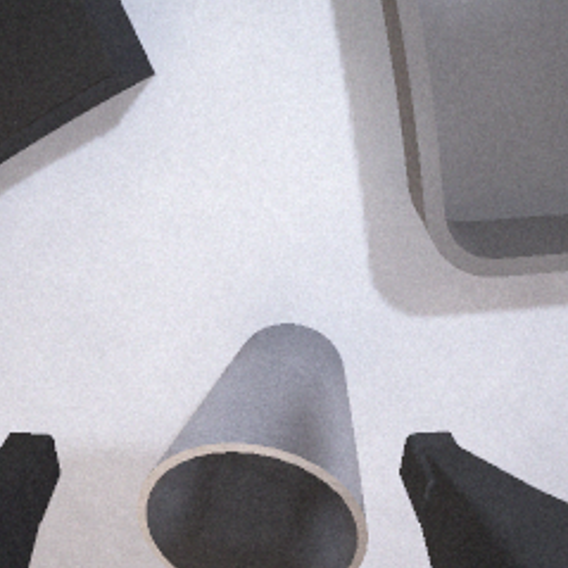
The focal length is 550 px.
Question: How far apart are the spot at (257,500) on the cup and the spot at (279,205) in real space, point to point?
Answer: around 11.9 cm

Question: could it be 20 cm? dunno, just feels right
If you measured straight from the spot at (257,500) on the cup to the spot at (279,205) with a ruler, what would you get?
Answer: around 11.9 cm

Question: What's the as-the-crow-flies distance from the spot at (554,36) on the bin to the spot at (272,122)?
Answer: around 11.9 cm

